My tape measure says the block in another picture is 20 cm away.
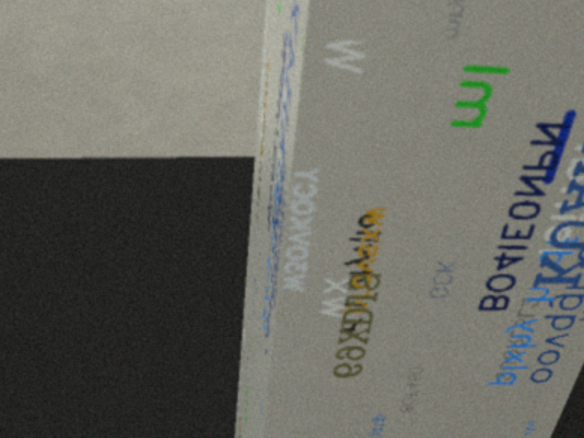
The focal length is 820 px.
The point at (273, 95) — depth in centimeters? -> 16.4
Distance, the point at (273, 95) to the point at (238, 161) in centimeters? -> 25
